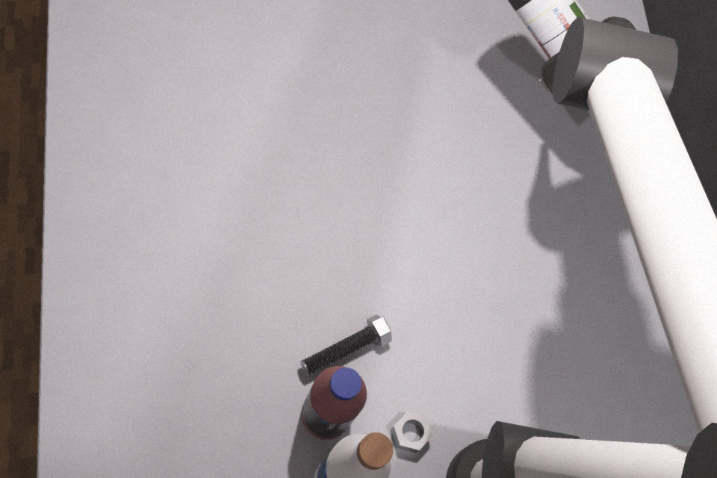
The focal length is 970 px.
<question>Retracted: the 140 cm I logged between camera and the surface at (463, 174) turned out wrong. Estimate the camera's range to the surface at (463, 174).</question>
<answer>121.6 cm</answer>
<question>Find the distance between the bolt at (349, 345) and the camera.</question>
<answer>109 cm</answer>
